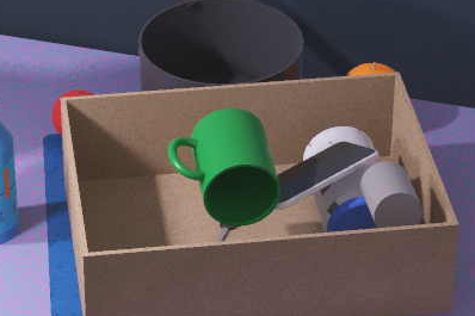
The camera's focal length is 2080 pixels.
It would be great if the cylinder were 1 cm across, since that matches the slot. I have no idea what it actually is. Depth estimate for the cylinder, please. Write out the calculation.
Actual size: about 5.1 cm
Edges: (367, 206), (411, 187)
Size in the image = sqrt((411 - 367)^2 + (206 - 187)^2) = 48 px
Depth = focal length * actual size / size in the image = 2080 * 5.1 / 48 = 221.0 cm
